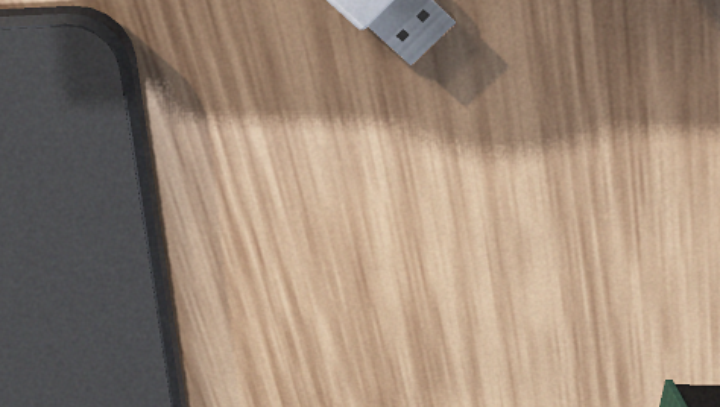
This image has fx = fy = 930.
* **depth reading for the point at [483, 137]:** 7.6 in.
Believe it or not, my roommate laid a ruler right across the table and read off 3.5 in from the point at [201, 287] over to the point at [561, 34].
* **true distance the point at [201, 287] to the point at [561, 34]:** 3.5 in.
